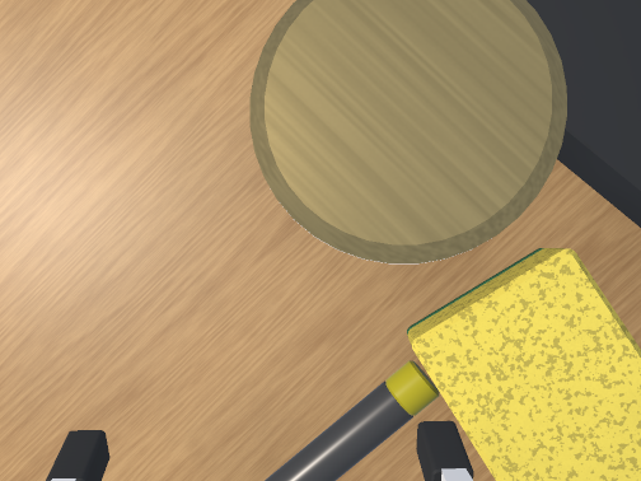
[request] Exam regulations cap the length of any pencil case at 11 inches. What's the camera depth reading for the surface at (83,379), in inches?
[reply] That's 10.2 inches.
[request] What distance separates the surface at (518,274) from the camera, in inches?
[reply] The depth is 8.5 inches.
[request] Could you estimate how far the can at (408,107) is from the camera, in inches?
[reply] 5 inches.
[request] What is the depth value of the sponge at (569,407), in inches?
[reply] Estimated at 8.2 inches.
